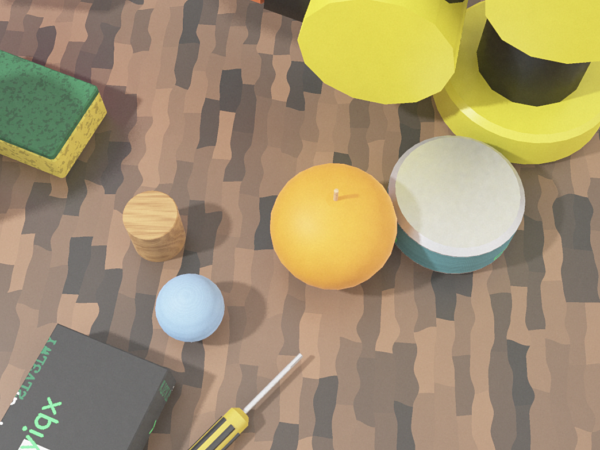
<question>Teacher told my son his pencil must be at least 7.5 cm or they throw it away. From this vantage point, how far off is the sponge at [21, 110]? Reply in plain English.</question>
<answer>The depth of the sponge at [21, 110] is 51.4 cm.</answer>
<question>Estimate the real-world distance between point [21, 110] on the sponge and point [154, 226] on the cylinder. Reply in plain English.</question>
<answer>The straight-line distance between point [21, 110] on the sponge and point [154, 226] on the cylinder is 12.5 cm.</answer>
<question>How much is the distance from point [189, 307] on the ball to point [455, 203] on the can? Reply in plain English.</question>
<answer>The direct distance between point [189, 307] on the ball and point [455, 203] on the can works out to 17 cm.</answer>
